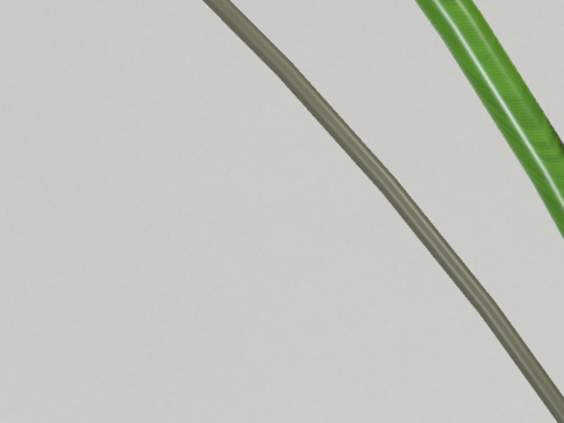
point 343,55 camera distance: 1.476 m.
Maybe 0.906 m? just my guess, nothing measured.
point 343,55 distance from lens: 1.476 m.
